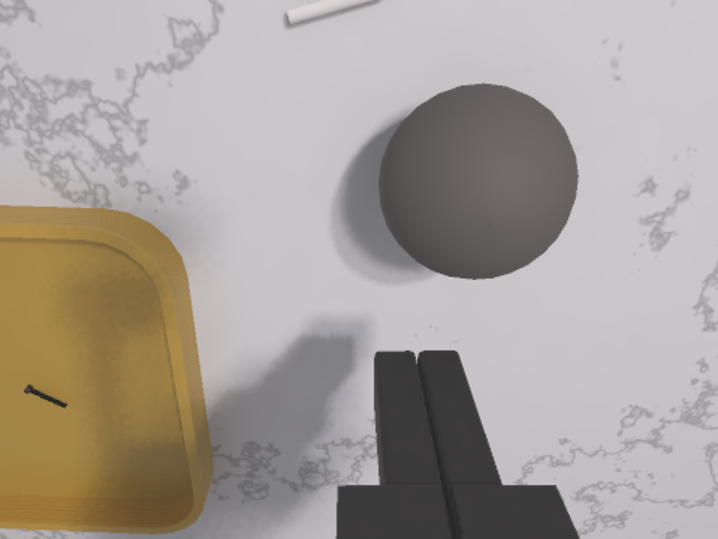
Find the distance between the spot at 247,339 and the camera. The camera is 24.7 centimetres from the spot at 247,339.
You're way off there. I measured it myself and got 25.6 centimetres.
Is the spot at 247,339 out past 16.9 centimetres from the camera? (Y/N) Y
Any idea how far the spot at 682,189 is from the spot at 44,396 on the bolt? 33.3 centimetres
